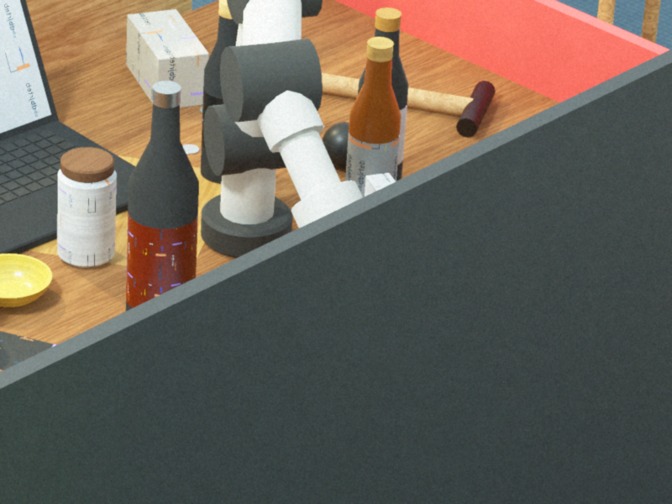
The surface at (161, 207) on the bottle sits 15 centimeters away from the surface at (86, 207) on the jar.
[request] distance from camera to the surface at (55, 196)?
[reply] 260 centimeters
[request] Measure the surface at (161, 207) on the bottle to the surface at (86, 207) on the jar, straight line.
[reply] 15 centimeters
